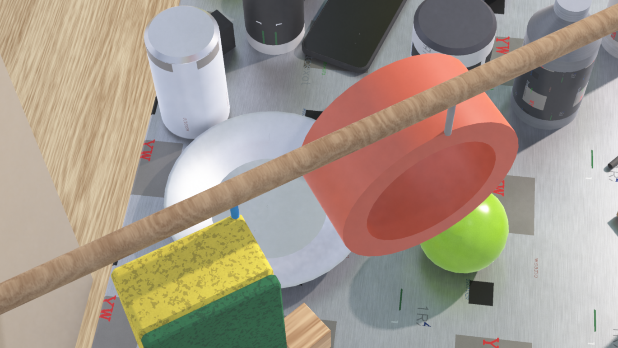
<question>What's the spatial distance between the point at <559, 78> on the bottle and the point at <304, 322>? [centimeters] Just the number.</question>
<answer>32</answer>
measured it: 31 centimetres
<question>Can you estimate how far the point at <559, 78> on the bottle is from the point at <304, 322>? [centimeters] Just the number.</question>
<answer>31</answer>
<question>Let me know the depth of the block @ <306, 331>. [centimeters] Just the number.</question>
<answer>85</answer>
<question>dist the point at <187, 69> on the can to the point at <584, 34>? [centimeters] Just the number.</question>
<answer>49</answer>
